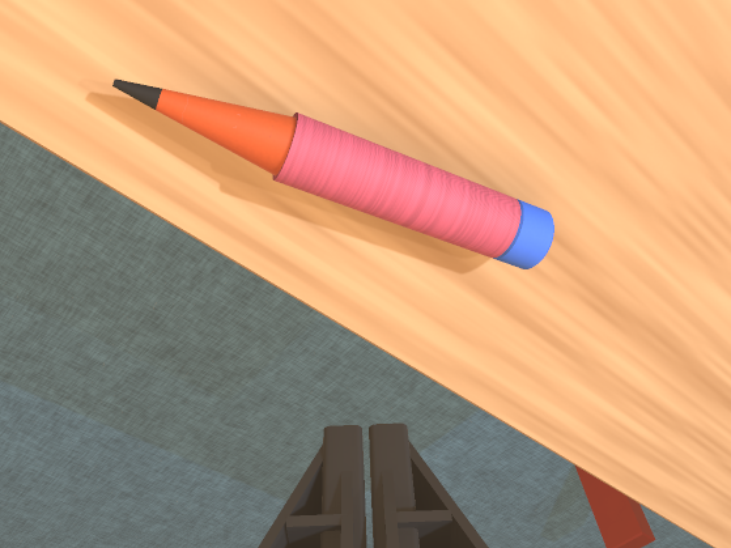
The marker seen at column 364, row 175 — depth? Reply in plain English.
The marker seen at column 364, row 175 sits 16.7 cm from the camera.
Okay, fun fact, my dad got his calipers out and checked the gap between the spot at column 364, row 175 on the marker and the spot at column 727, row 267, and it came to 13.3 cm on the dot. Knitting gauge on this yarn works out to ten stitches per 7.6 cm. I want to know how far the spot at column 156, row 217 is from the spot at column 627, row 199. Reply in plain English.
The distance from the spot at column 156, row 217 to the spot at column 627, row 199 is 118.1 cm.
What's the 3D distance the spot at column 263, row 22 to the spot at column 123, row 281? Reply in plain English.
Measured point to point, the spot at column 263, row 22 and the spot at column 123, row 281 are 129.5 cm apart.
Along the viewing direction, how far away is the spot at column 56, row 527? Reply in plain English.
The camera depth at the spot at column 56, row 527 is 187.8 cm.
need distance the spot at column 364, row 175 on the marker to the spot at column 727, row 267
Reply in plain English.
The segment joining the spot at column 364, row 175 on the marker and the spot at column 727, row 267 has a length of 13.3 cm.
